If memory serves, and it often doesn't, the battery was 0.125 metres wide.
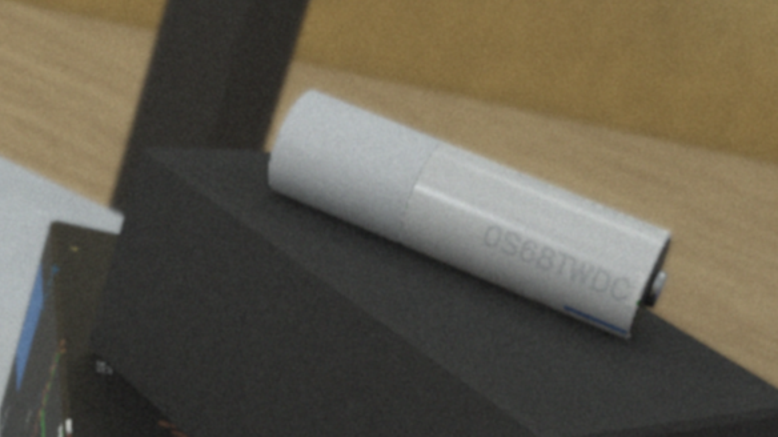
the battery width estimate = 0.014 metres
